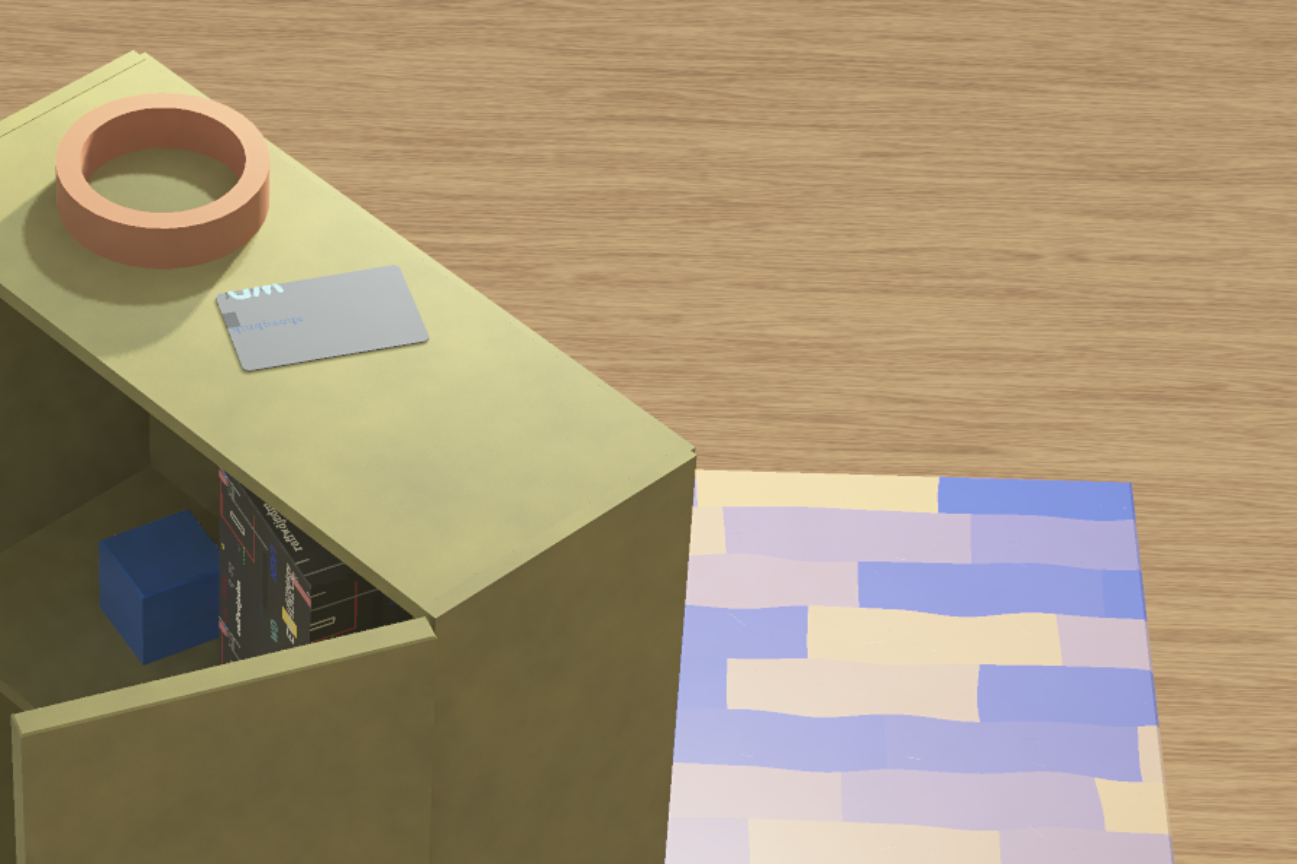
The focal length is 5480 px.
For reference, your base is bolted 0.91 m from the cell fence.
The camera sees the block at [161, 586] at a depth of 2.63 m.
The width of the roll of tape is 0.1 m.
